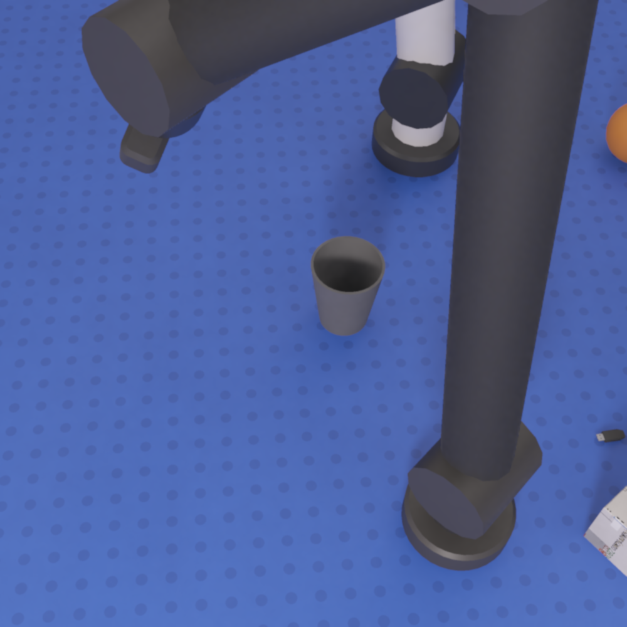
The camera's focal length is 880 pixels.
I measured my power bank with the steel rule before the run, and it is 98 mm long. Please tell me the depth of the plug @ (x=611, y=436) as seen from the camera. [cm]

92.3 centimetres

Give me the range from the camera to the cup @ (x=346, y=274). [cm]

99.7 centimetres

